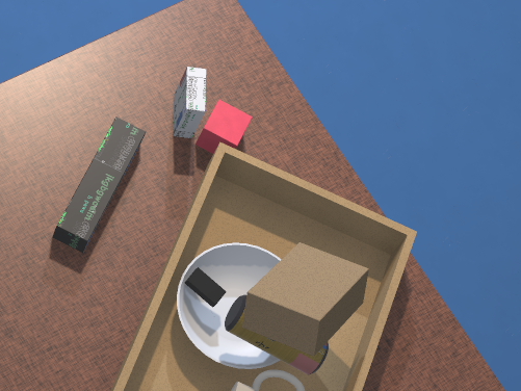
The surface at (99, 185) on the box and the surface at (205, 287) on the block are 0.2 metres apart.
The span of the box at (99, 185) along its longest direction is 0.19 metres.
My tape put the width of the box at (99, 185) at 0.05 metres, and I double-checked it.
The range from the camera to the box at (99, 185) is 2.59 metres.
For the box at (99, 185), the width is 0.05 metres.
